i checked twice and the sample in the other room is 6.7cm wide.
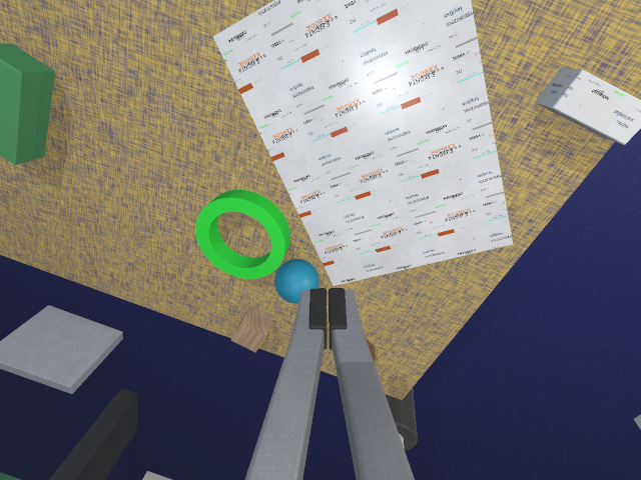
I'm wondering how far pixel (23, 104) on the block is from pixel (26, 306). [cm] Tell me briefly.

Looks like 202.8cm.

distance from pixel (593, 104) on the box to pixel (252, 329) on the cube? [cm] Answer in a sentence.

It's about 41.3cm.

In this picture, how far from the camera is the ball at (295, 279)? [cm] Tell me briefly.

About 35.6cm.

